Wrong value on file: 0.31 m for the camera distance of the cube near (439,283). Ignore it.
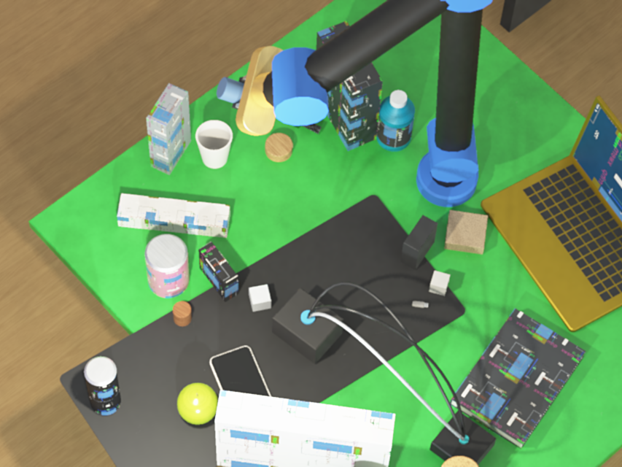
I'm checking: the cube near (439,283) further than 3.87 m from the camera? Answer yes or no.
no
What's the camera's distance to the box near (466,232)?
3.42 m
